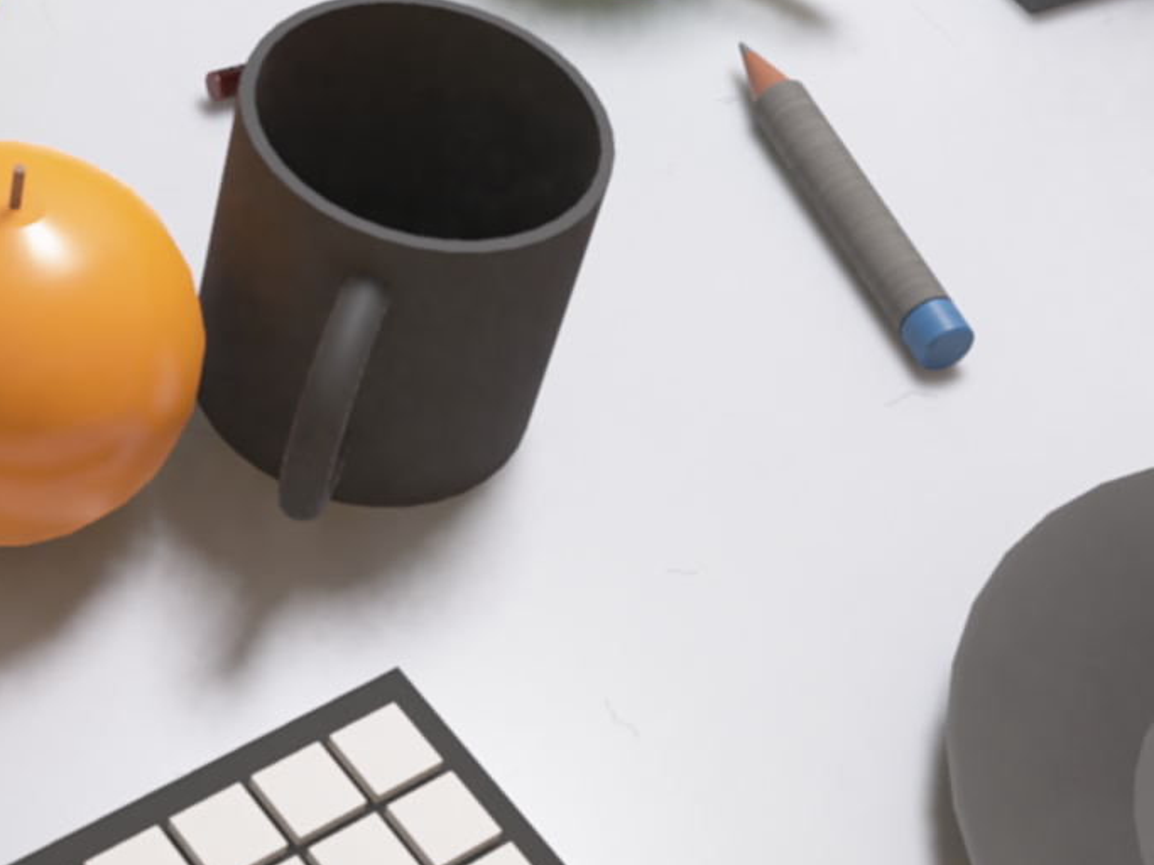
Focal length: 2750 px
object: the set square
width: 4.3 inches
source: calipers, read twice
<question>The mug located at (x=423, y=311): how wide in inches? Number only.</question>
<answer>3.1</answer>
